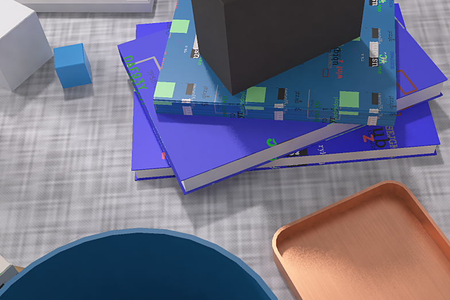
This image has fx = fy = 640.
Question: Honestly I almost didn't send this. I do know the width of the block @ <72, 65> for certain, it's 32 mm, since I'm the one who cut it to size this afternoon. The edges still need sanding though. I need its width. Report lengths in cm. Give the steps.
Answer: Real size = 3.2 cm (from the question)
There's nothing to calculate: the width is 3.2 cm.
